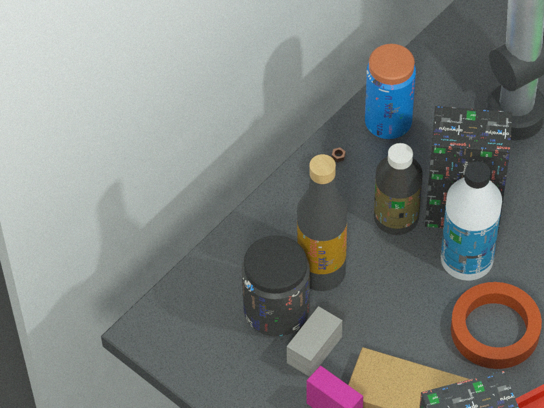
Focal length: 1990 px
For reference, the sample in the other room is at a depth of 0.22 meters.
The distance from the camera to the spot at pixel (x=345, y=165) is 2.57 meters.
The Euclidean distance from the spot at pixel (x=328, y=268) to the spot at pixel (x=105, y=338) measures 0.29 meters.
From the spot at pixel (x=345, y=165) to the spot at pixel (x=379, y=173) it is 0.14 meters.
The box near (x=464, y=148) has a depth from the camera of 2.36 meters.
